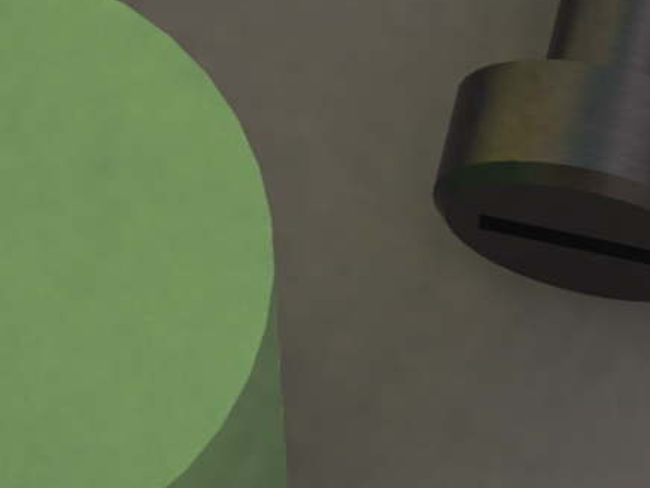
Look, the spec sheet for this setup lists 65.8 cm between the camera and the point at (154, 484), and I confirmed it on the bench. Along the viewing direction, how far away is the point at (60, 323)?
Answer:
66.3 cm
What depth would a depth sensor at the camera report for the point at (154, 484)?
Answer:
65.8 cm
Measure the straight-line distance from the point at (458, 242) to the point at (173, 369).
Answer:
7.5 cm
